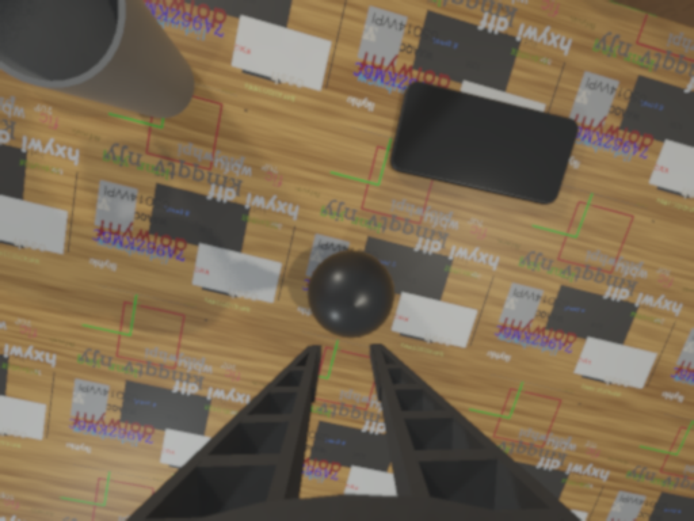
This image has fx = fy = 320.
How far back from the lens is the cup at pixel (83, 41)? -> 20.6 centimetres
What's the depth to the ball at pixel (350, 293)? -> 21.2 centimetres
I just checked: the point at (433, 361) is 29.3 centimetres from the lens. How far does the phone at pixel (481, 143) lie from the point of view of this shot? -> 25.4 centimetres
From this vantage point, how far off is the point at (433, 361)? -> 29.3 centimetres
